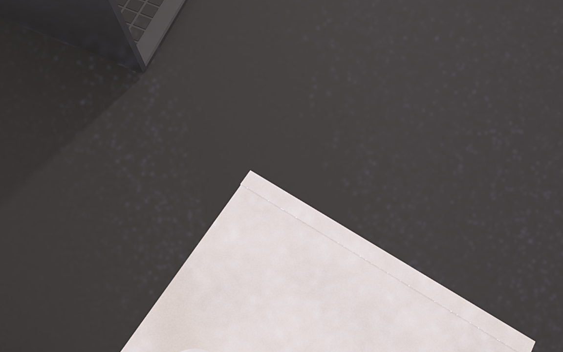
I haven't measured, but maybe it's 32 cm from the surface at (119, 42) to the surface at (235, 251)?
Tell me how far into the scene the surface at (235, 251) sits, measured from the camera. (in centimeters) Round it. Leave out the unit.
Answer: 44
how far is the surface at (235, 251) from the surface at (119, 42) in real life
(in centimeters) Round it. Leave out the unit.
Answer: 37
